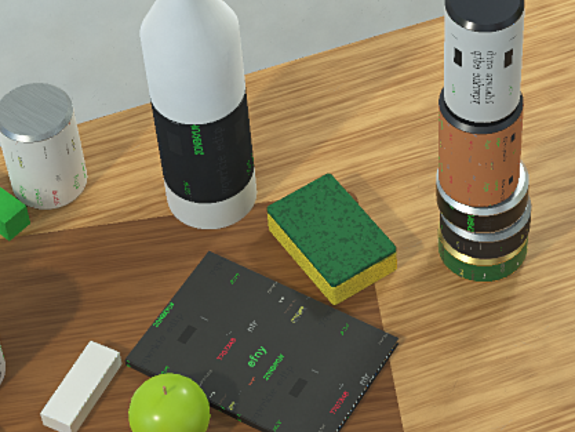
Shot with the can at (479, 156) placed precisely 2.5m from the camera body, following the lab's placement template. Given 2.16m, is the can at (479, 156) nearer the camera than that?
Nope.
